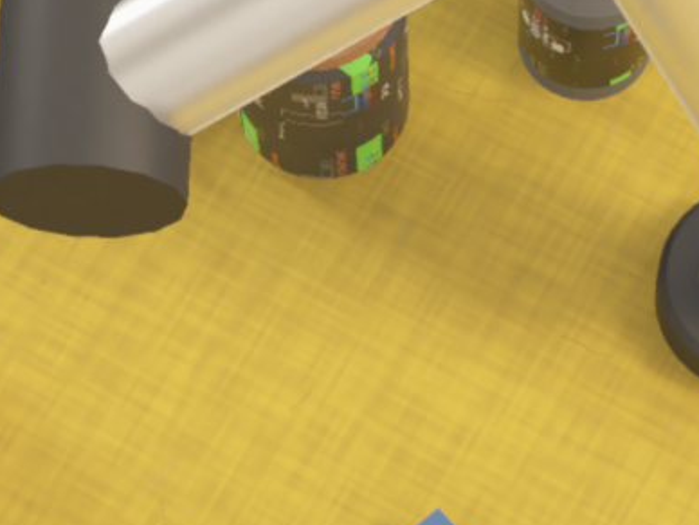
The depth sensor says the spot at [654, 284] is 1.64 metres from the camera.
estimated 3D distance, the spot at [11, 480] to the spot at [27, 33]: 0.42 metres
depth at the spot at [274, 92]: 1.57 metres
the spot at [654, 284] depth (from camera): 1.64 metres
